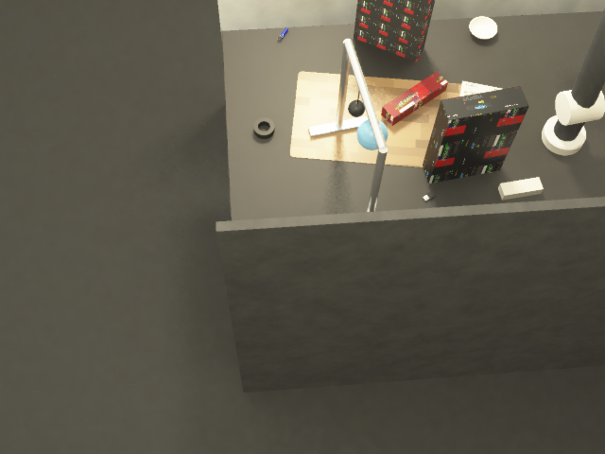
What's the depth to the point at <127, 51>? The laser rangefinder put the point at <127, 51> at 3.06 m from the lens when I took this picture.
3.06 m.
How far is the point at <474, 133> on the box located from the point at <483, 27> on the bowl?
About 0.54 m.
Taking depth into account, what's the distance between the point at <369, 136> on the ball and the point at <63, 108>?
About 1.54 m.
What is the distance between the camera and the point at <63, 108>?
About 2.94 m.
